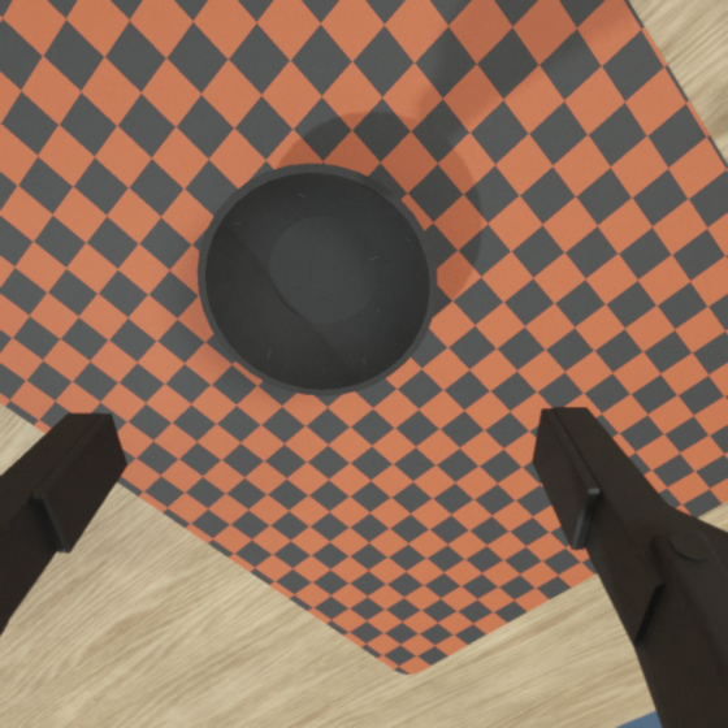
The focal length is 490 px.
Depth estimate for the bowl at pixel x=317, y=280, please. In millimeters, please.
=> 209mm.
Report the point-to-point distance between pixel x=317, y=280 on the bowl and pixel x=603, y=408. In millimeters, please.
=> 151mm.
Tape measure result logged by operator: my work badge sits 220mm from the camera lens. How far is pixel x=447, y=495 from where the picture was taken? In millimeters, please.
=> 265mm.
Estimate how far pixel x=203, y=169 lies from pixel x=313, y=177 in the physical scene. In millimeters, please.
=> 51mm.
